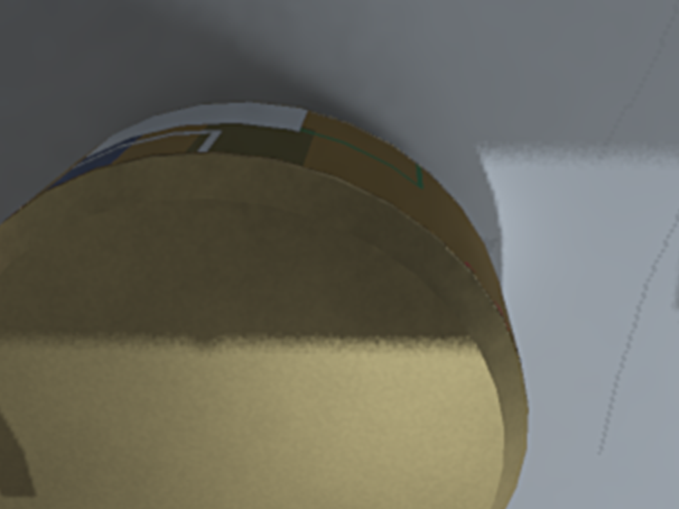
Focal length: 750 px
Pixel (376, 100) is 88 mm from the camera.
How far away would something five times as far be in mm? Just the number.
440
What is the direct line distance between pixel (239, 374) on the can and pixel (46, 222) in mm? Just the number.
22
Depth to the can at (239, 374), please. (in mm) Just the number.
74
